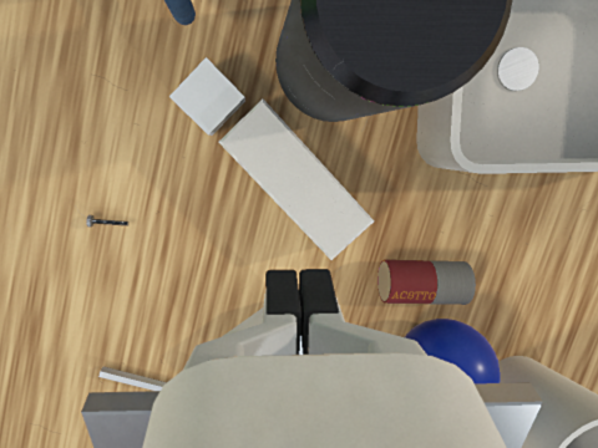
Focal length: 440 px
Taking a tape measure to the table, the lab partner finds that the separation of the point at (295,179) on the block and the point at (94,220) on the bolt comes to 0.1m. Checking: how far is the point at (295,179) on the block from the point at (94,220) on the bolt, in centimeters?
No need to estimate: it's 10 cm.
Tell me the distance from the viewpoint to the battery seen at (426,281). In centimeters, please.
21.2 cm.
